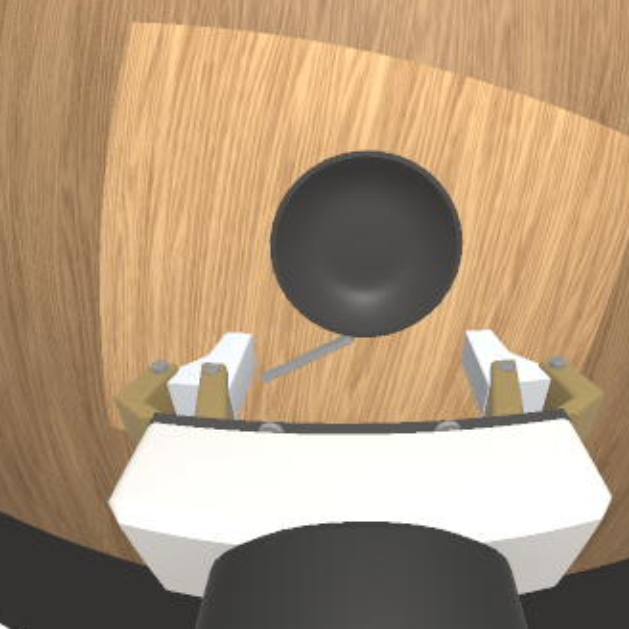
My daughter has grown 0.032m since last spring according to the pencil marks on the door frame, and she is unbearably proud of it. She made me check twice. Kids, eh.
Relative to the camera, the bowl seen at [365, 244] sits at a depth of 0.224m.
